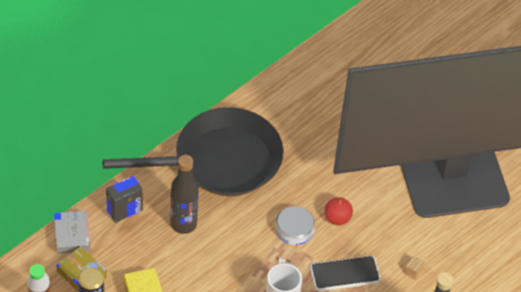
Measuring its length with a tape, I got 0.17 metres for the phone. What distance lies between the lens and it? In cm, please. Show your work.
Physical size ≈ 17.0 cm (from the question)
Edges: (312, 277), (377, 268)
Size in pixels = √((377 − 312)² + (277 − 268)²) = 66 px
Focal length ≈ 1800 px
Depth = focal length × physical size ÷ size in pixels = 1800 × 17.0 ÷ 66 = 463.6 cm
